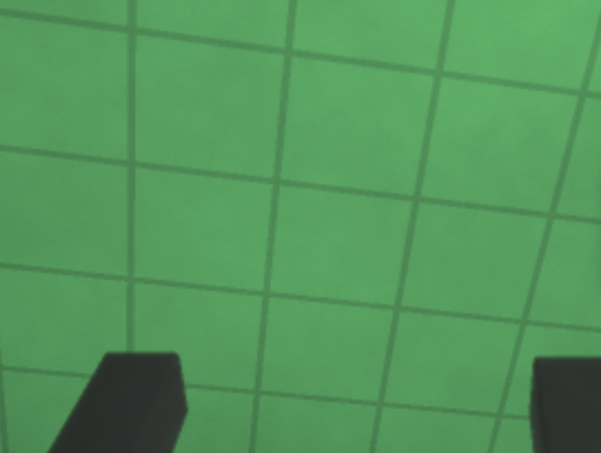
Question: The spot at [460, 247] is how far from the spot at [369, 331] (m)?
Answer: approx 0.032 metres

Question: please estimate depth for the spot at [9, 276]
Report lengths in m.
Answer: About 0.214 metres from the camera.

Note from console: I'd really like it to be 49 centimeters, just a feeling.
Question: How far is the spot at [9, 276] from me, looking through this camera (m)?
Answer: I'd say 0.214 metres.

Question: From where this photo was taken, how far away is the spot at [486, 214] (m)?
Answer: The depth is 0.191 metres.

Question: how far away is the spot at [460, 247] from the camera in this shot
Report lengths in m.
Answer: 0.197 metres or so.

